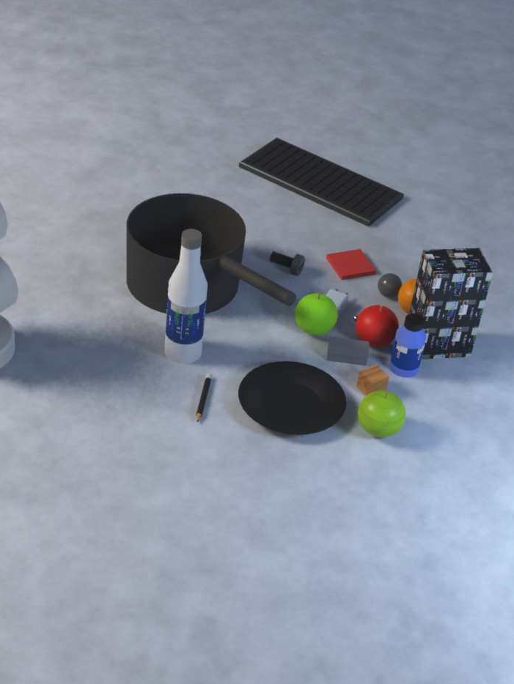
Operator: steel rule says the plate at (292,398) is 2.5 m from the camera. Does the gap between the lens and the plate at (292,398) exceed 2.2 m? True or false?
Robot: True.
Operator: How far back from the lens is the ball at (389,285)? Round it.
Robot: 2.8 m.
